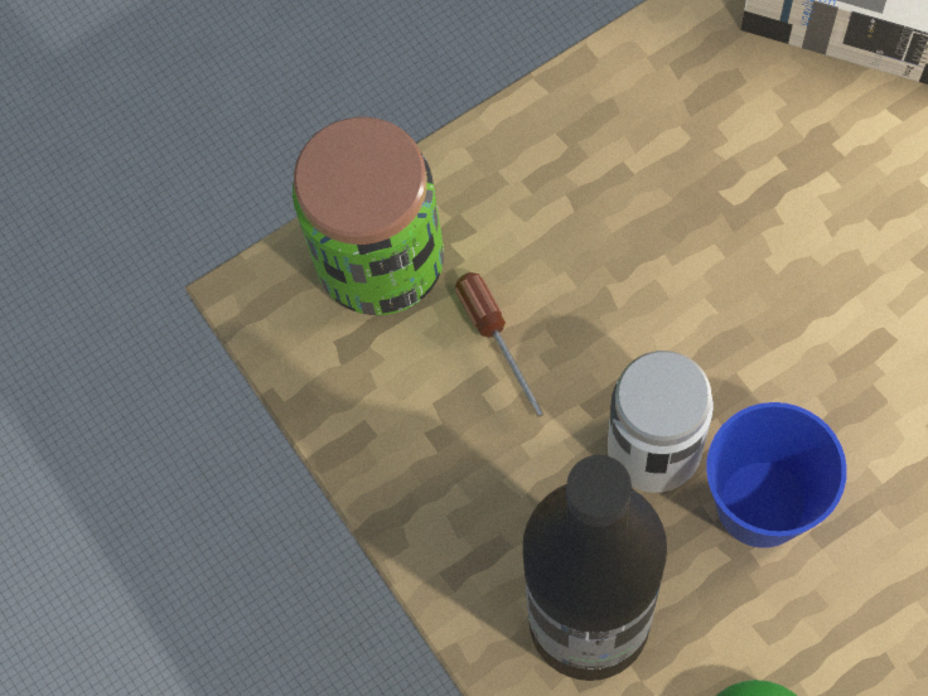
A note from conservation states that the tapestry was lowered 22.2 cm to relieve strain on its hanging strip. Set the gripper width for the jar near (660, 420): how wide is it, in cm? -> 5.8cm
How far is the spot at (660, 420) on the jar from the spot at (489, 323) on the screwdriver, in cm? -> 16.8cm
